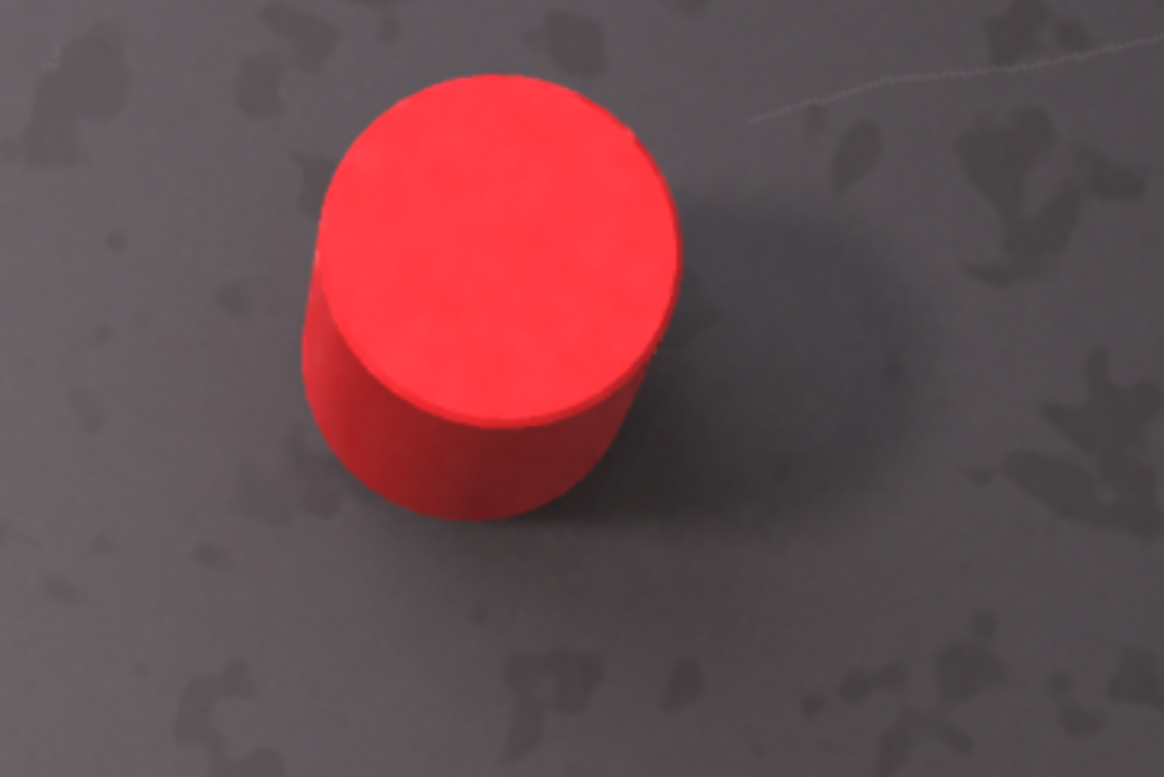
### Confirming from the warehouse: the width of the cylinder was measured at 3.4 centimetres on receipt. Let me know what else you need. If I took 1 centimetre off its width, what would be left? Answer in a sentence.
Going by the figure you gave, it's 2.4 centimetres.

